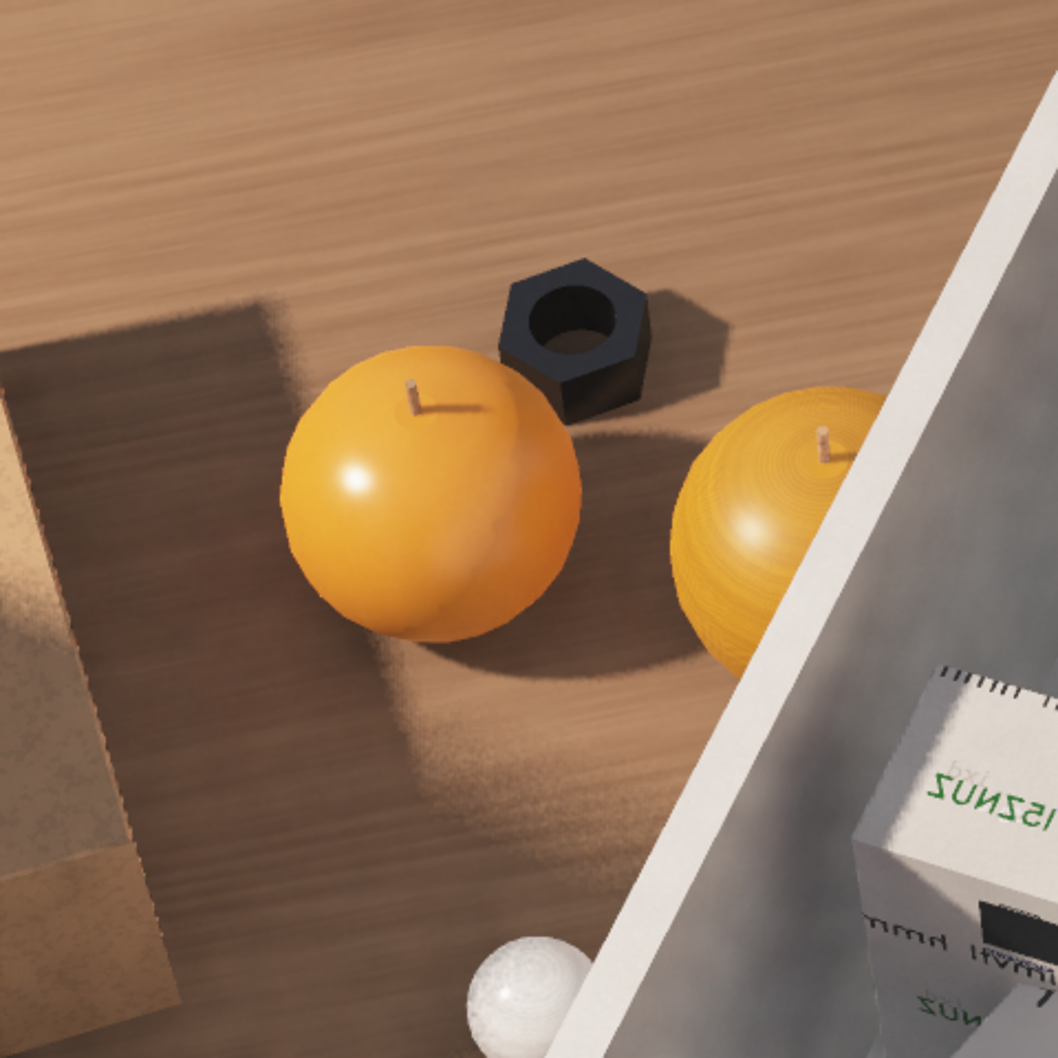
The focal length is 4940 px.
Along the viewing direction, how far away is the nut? Its depth is about 115.9 cm.
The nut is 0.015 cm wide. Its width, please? About 3.4 cm, going by the photo. Is 0.015 cm a typo?
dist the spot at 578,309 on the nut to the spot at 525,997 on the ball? Around 19.9 cm, point to point.
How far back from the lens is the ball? The camera is 102.7 cm from the ball.
